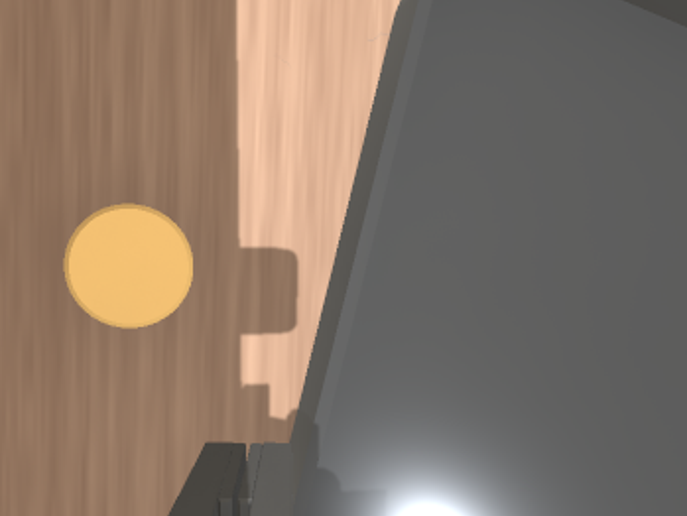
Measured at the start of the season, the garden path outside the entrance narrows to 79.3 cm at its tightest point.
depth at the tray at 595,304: 25.1 cm.
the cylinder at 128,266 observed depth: 17.8 cm.
